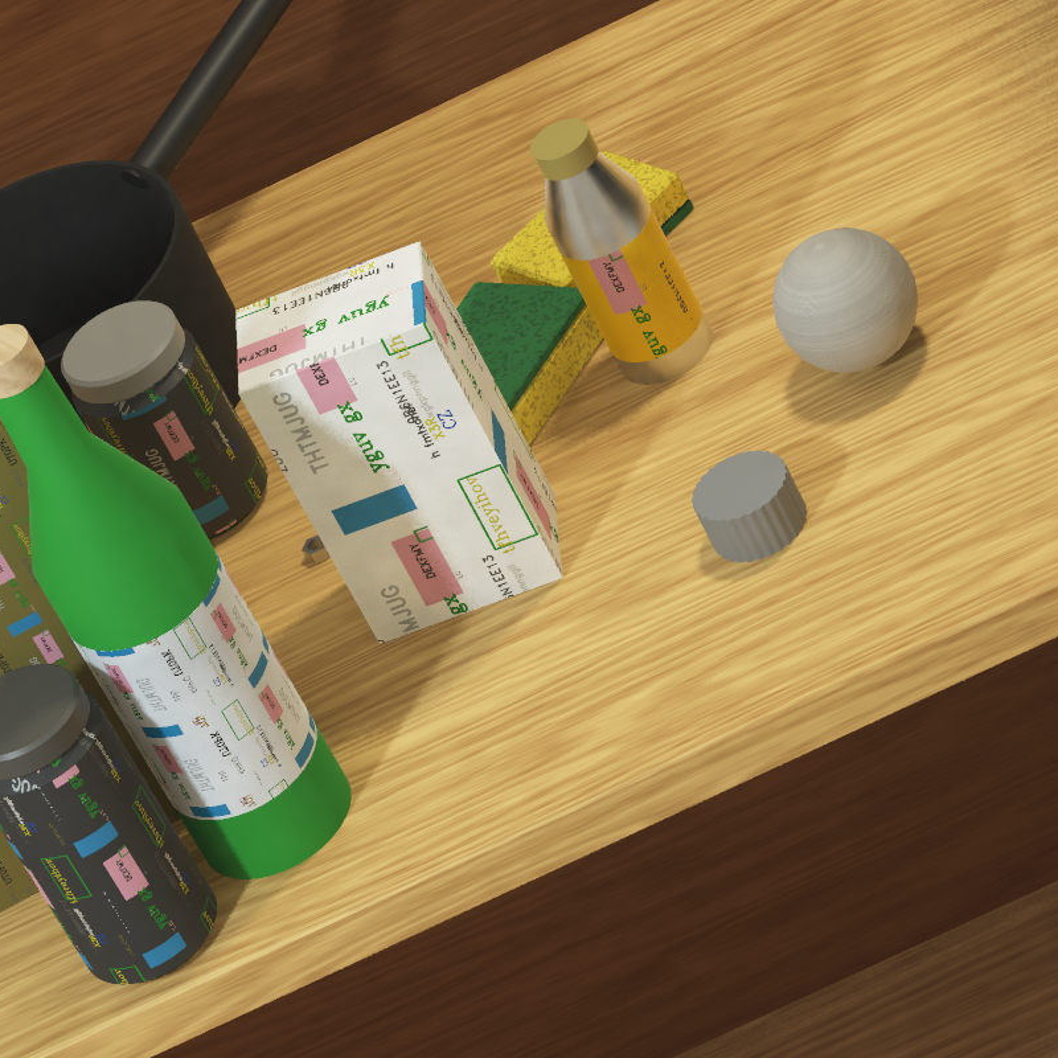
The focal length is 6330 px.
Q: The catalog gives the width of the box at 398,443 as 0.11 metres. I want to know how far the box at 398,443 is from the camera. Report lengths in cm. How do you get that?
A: Actual size = 11.0 cm (your figure)
Opposite edges: (298, 497), (499, 391)
Apparent size = sqrt((499 - 298)^2 + (497 - 391)^2) = 227 px
Distance from the camera = focal length * actual size / apparent size = 6330 * 11.0 / 227 = 306.7 cm
